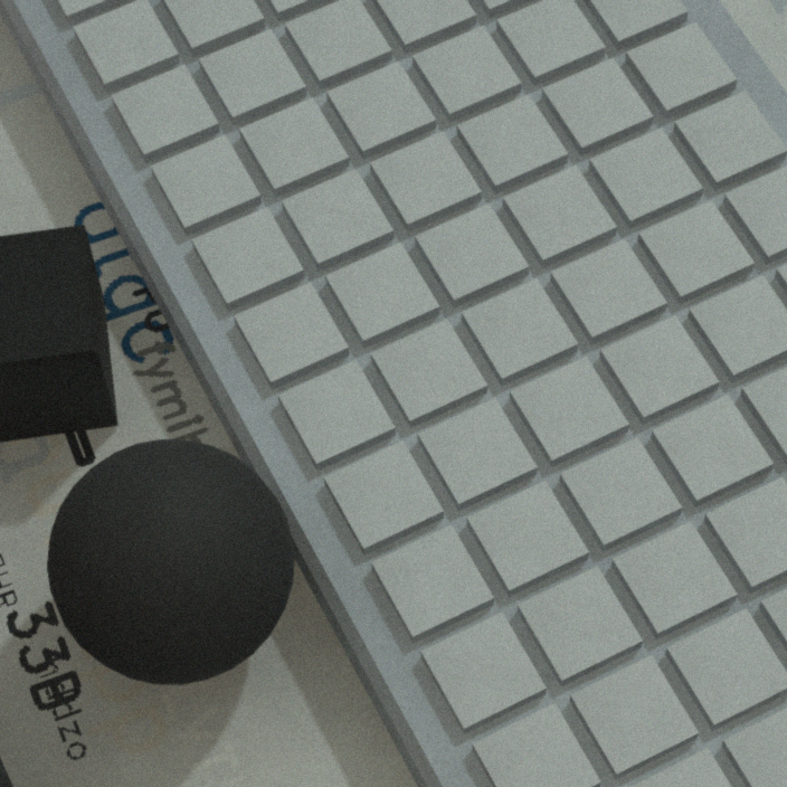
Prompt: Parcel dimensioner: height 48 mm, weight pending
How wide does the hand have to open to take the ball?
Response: Approx. 42 mm.

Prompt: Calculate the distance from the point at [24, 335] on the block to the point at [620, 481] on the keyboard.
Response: Approx. 110 mm.

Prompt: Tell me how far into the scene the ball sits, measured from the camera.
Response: Approx. 358 mm.

